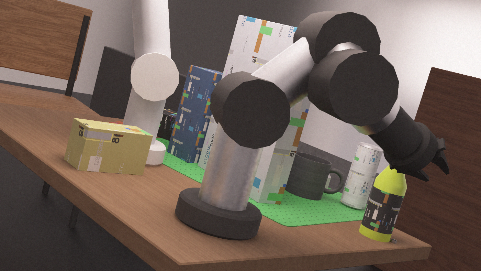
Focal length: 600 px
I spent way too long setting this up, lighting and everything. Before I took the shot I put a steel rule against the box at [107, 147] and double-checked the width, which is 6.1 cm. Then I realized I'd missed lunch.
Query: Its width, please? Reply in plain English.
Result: 6.1 cm wide.
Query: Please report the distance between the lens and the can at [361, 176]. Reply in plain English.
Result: Depth: 89.2 cm.
